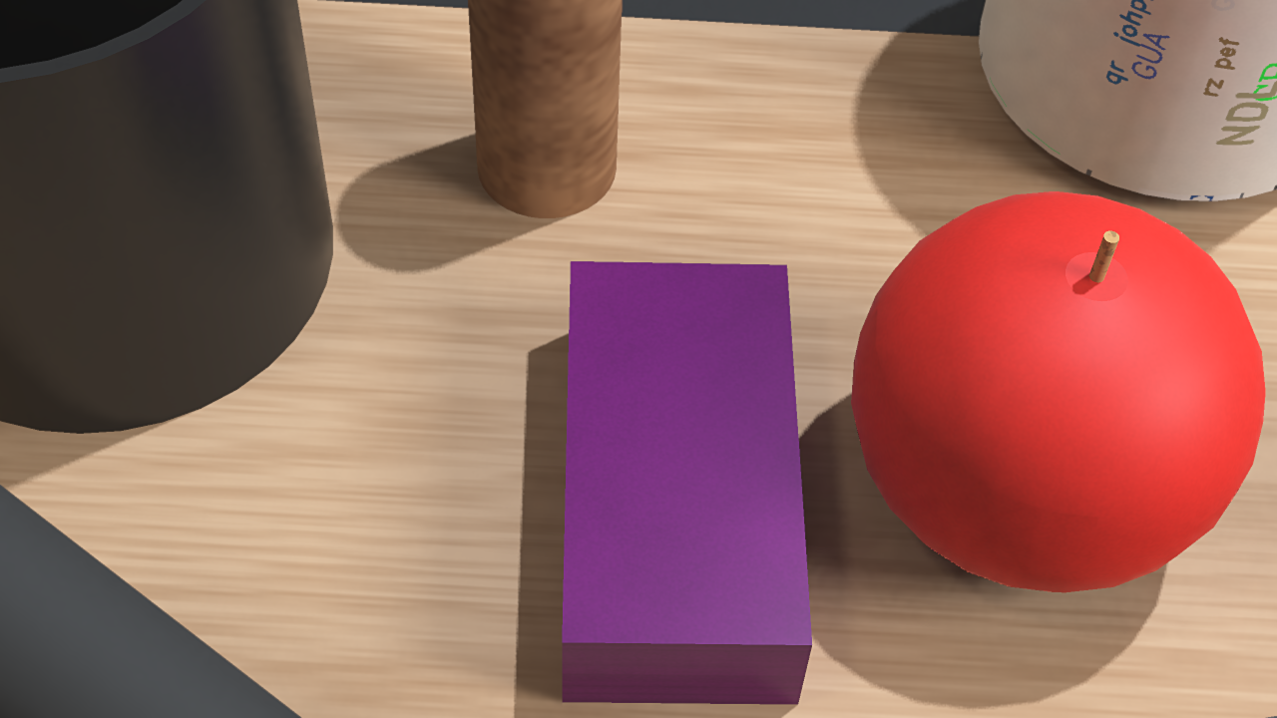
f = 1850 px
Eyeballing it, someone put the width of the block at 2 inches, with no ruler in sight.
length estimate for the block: 3.3 inches
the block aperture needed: 1.6 inches
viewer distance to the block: 12.9 inches
